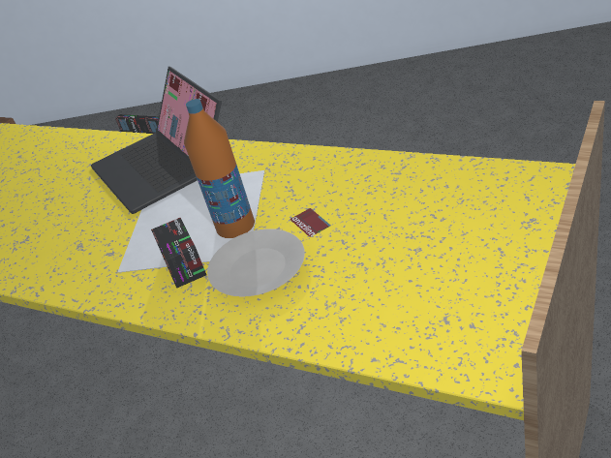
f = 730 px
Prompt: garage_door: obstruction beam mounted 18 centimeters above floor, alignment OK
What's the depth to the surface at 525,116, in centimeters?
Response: 316

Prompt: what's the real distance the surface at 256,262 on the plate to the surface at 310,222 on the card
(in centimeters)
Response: 16

